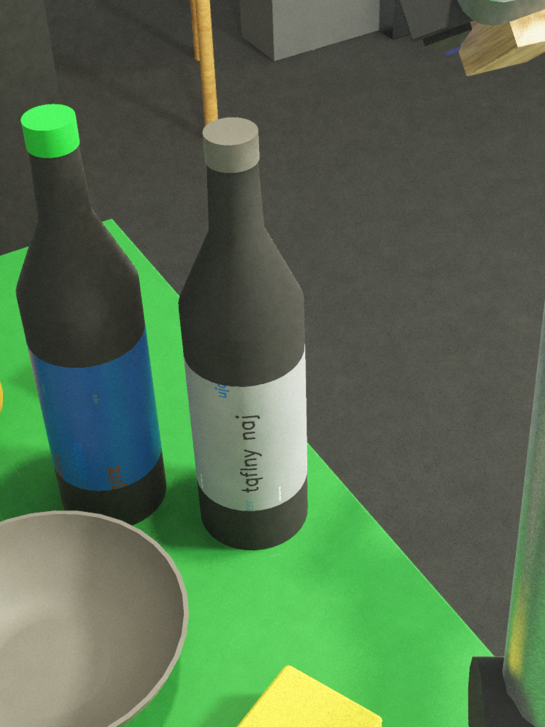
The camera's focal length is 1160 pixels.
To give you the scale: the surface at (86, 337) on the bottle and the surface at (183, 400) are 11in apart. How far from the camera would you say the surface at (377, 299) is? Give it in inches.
Approx. 99.4in.
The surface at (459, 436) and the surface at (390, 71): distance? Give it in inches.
Approx. 59in.
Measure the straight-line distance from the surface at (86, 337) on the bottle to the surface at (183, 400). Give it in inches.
11in.
